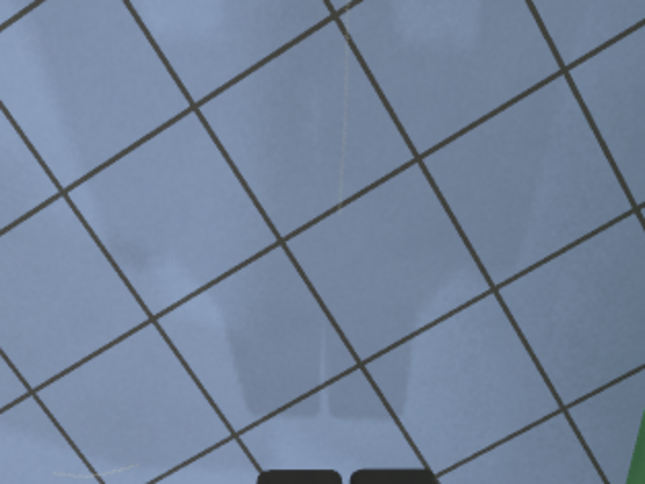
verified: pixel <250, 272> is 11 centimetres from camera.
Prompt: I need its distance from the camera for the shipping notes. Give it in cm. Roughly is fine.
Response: 11 centimetres.

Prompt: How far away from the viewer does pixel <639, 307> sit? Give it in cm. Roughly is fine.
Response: 11 centimetres.

